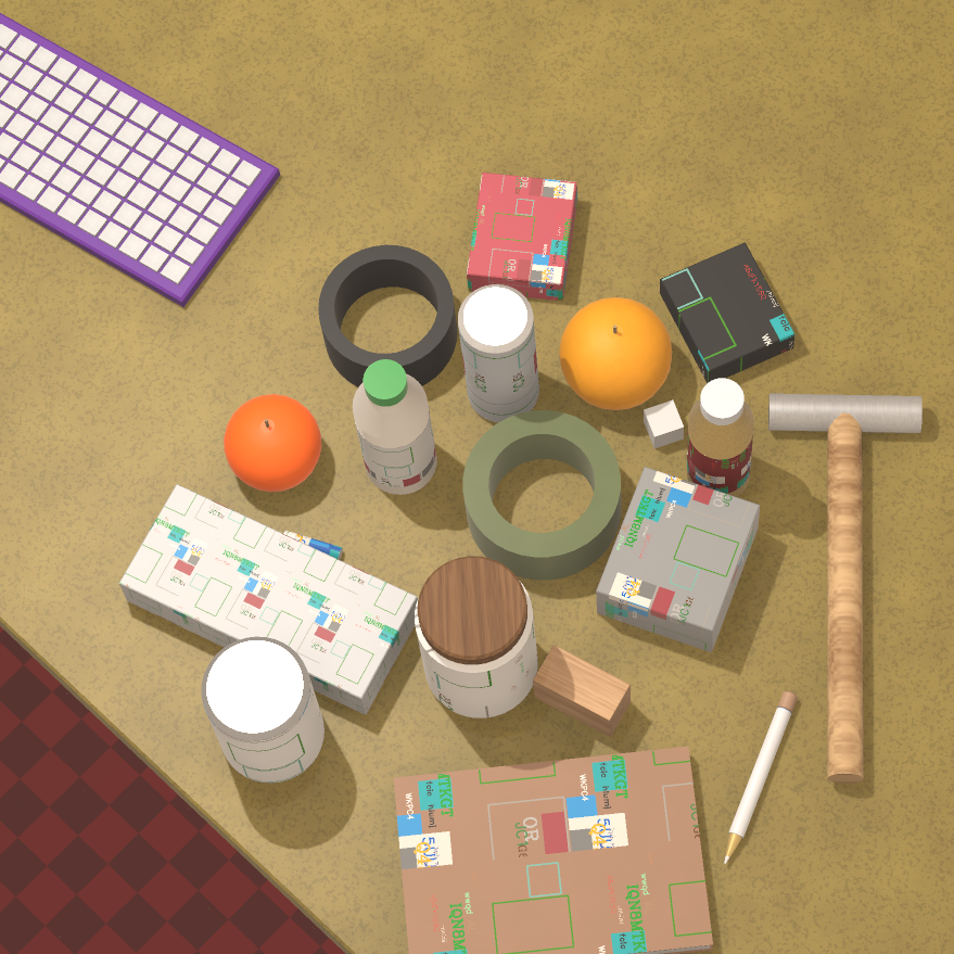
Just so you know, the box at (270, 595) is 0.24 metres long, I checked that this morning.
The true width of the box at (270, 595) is 0.09 metres.
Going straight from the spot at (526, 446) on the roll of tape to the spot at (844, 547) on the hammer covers 0.29 metres.
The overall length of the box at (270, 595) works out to 0.24 metres.
